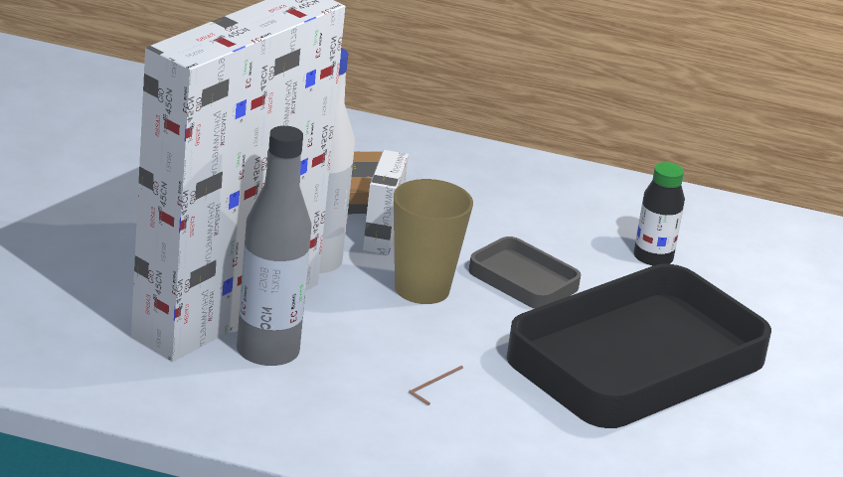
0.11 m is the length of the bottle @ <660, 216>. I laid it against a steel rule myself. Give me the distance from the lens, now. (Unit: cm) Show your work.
Physical span ≈ 11.0 cm (from the question)
Edge pixels: (651, 265), (670, 163)
Span in pixels = √((670 − 651)² + (265 − 163)²) = 104 px
Focal length ≈ 2330 px
Distance = focal length × physical span ÷ span in pixels = 2330 × 11.0 ÷ 104 = 246.4 cm
